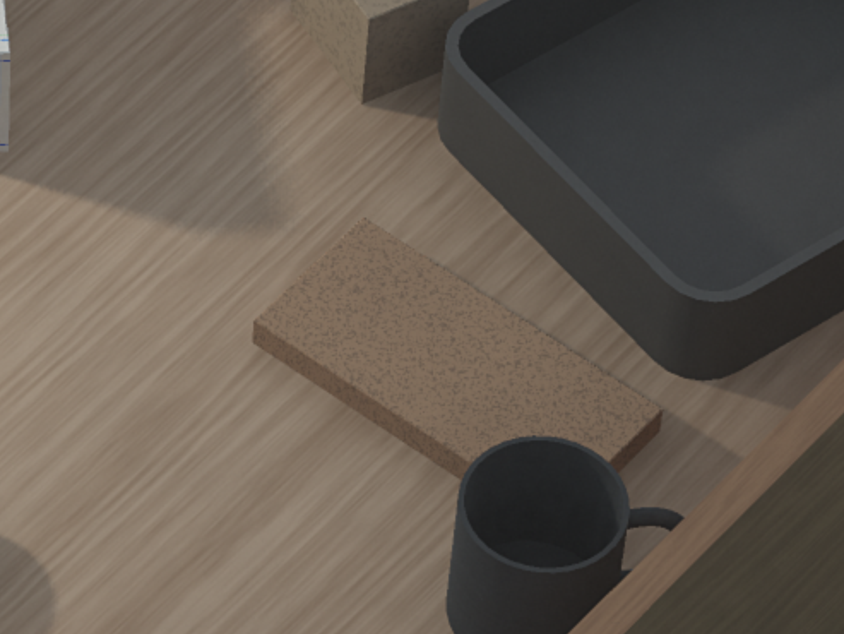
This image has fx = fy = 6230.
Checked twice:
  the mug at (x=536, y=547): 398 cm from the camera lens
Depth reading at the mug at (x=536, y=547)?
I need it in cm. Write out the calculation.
Depth ≈ 398.0 cm (your figure)
So the depth is 398.0 cm.
